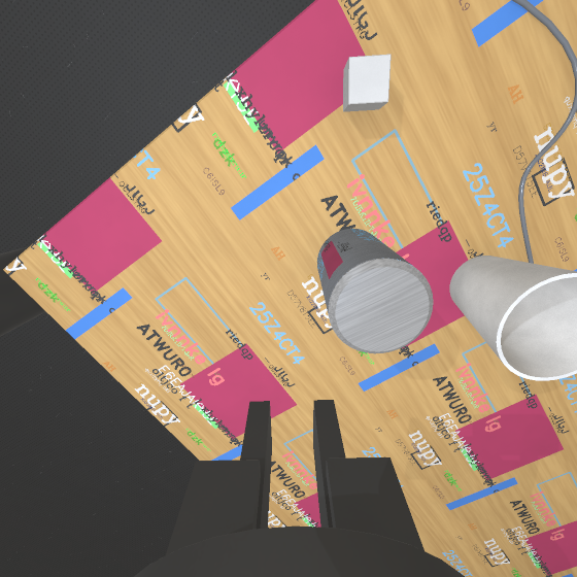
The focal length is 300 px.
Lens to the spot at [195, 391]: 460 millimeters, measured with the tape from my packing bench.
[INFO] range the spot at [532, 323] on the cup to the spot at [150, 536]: 2579 millimeters.
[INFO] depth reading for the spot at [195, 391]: 460 millimeters.
